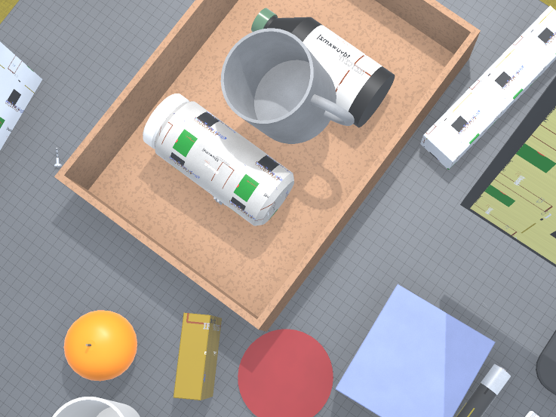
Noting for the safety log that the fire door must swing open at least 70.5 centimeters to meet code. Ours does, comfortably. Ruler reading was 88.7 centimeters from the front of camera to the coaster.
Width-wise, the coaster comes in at 11.1 centimeters.
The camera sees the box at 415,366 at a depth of 82.7 centimeters.
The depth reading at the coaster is 88.7 centimeters.
